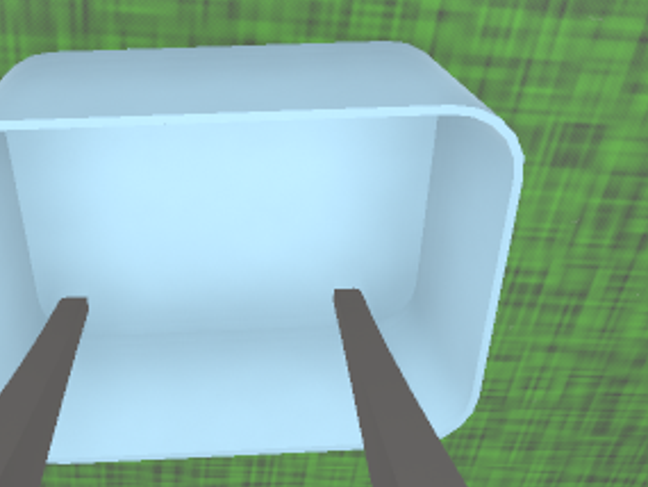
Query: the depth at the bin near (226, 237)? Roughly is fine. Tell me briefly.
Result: About 0.22 metres from the camera.
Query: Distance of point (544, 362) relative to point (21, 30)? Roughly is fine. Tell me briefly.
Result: Somewhere around 0.25 metres.
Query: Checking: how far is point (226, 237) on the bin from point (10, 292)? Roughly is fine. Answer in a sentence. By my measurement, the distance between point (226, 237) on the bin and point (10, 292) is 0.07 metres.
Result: I get 0.07 metres.
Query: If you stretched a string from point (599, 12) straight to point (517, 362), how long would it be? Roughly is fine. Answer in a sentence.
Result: I get 0.14 metres.
